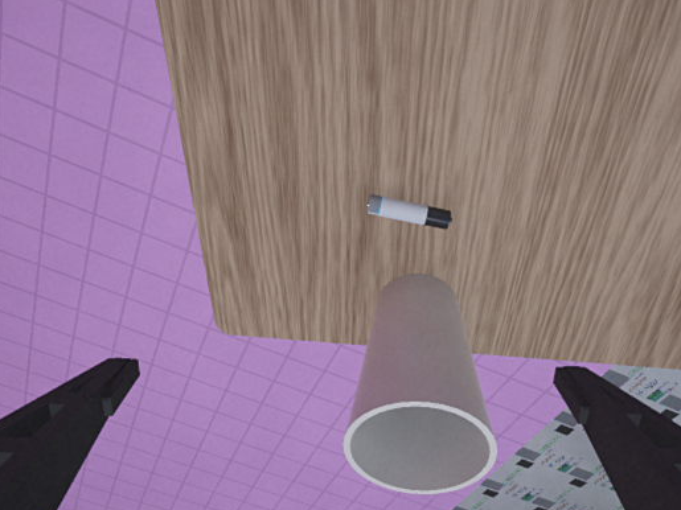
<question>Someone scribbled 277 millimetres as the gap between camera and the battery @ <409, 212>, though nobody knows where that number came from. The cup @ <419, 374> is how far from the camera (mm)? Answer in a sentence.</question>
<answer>The cup @ <419, 374> sits about 235 millimetres away.</answer>
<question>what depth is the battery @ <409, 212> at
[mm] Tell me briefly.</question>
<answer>275 millimetres.</answer>
